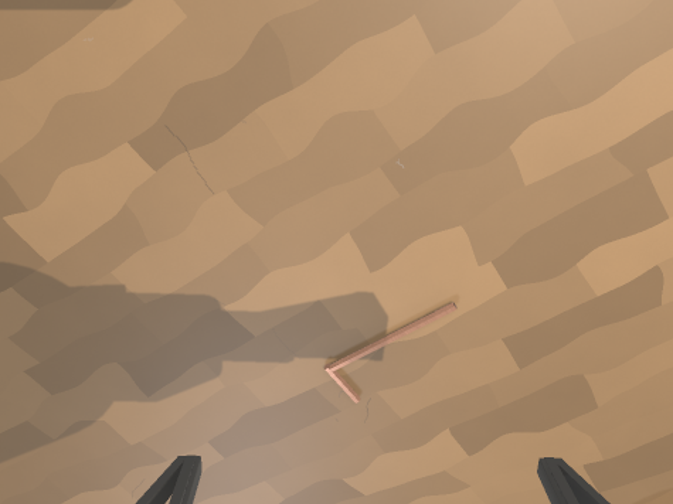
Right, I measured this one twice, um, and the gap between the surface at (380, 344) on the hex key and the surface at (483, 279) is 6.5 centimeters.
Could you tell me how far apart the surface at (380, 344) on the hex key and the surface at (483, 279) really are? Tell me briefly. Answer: According to the information above, 6.5 centimeters.
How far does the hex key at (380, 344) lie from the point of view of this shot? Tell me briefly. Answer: Depth: 33.3 centimeters.
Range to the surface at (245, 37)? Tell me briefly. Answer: 26 centimeters from the camera.
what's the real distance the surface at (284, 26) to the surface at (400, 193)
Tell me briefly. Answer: Straight line: 8.9 centimeters.
